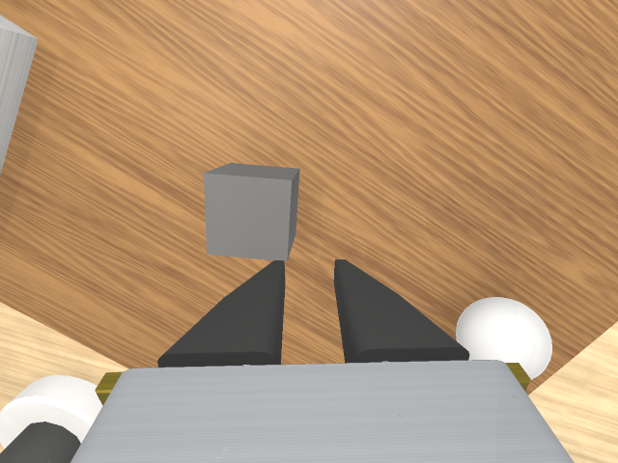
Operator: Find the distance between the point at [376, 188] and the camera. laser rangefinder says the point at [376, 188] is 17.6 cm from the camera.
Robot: 17.6 cm.
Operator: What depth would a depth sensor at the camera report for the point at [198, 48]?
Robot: 15.9 cm.
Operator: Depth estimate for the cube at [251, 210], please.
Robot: 14.3 cm.
